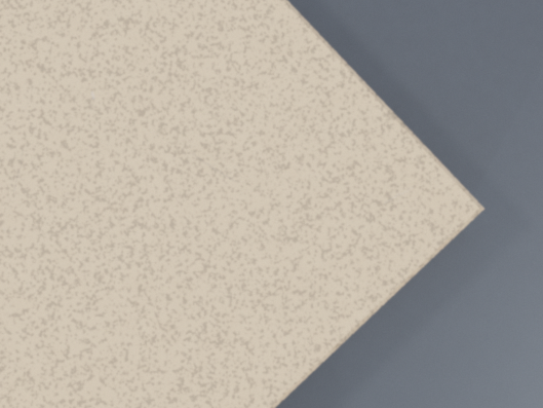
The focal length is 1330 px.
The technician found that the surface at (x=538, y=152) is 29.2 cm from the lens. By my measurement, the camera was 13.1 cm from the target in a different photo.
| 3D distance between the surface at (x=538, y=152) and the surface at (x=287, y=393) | 7.7 cm |
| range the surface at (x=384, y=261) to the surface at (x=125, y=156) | 5.6 cm |
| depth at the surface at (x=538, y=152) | 29.2 cm |
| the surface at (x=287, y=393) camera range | 26.9 cm |
